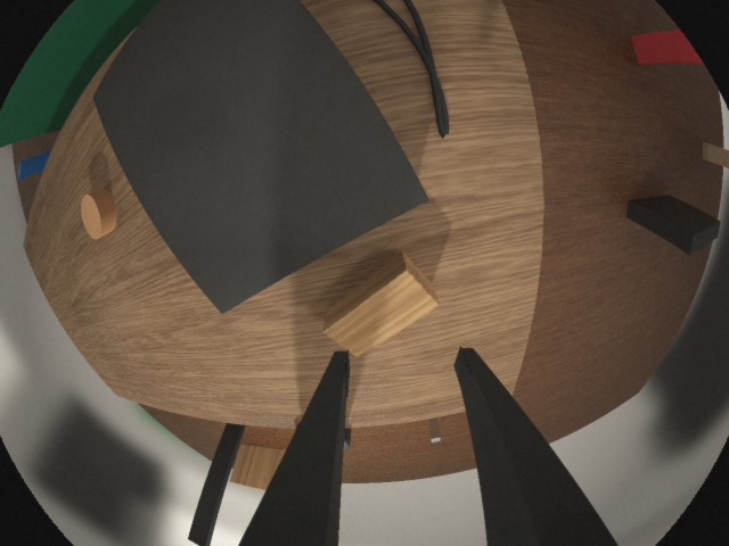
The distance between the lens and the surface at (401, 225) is 17.4 centimetres.
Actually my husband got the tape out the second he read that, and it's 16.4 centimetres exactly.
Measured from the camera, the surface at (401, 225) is 16.4 centimetres away.
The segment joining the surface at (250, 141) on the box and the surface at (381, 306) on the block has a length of 12.5 centimetres.
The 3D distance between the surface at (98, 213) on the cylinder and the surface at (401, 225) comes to 28.4 centimetres.
